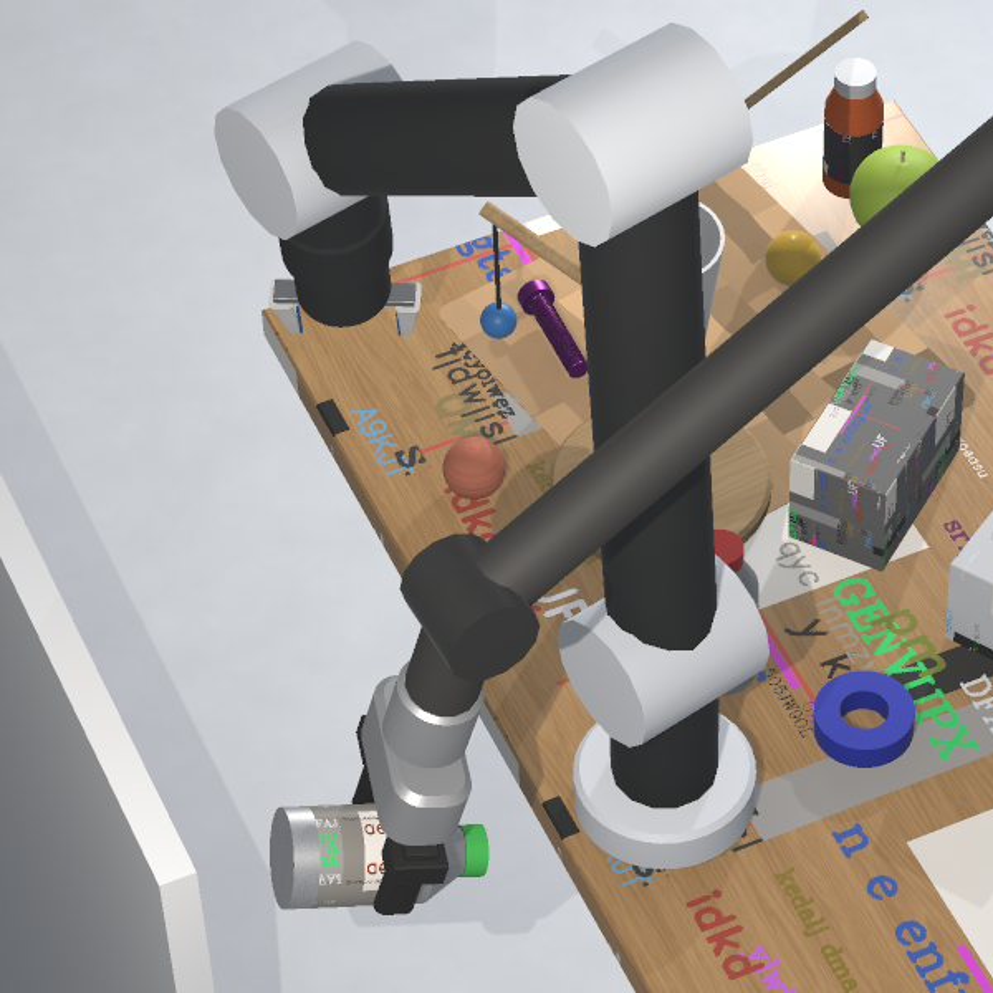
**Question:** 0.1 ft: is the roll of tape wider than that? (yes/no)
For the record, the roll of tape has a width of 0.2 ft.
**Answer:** yes

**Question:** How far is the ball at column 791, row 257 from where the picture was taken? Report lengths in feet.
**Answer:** about 9.2 ft

